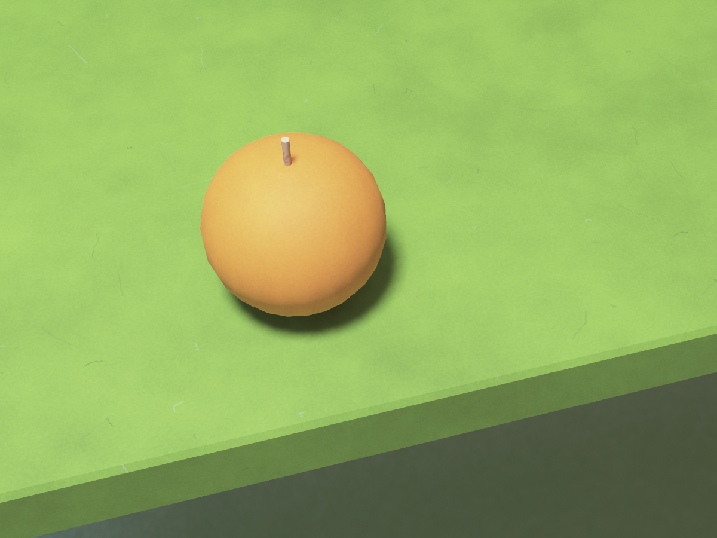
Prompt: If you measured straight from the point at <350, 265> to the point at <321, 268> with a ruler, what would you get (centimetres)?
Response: 1 cm

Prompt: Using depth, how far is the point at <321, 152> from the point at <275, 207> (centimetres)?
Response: 2.6 cm

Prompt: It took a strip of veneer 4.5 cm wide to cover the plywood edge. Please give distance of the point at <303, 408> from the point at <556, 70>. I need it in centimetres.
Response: 19.1 cm

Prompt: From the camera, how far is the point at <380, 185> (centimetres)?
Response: 39.5 cm

